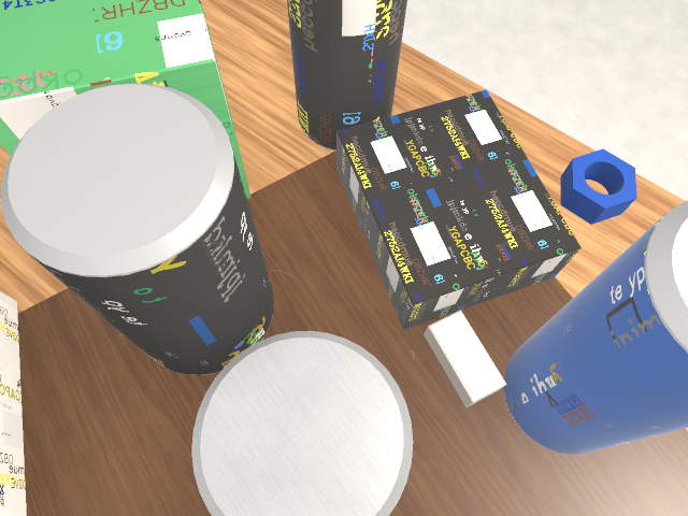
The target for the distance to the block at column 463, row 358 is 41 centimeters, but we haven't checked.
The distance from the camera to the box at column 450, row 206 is 25 centimeters.
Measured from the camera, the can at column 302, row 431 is 21 centimeters away.
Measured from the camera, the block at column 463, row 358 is 24 centimeters away.
